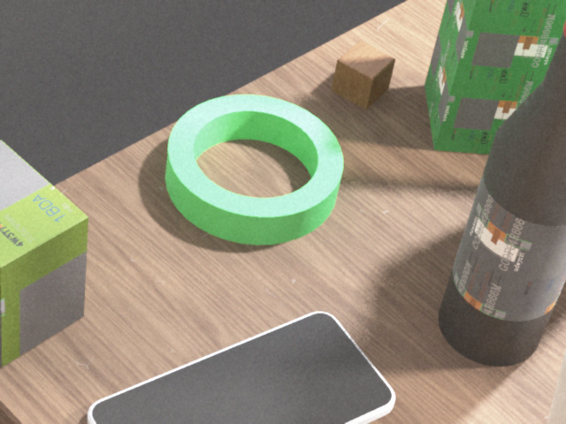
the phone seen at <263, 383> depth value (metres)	0.764
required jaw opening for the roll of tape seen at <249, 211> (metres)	0.103
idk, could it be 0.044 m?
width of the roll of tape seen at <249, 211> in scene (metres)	0.103
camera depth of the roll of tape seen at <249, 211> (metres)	0.829
